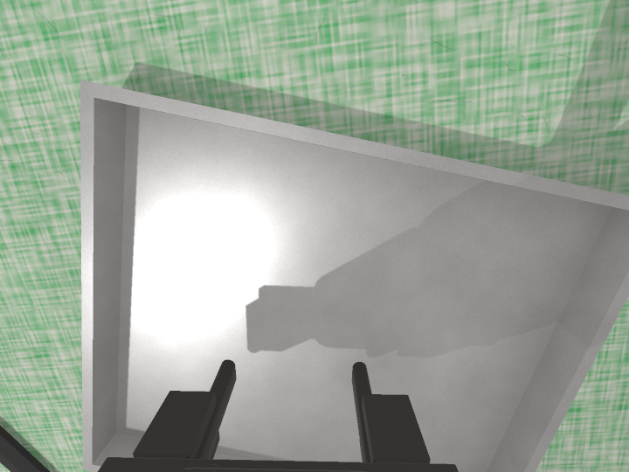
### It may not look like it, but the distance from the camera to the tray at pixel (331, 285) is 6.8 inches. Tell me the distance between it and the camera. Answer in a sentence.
I'll go with the given 6.8 inches.

